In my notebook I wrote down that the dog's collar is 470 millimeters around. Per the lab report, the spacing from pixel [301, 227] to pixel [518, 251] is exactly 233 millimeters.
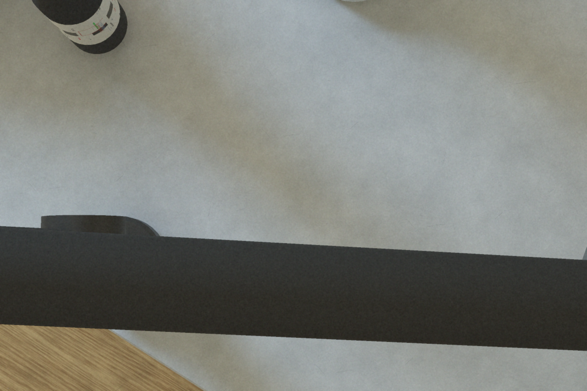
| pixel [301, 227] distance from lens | 997 millimeters |
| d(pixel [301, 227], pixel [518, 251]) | 233 millimeters |
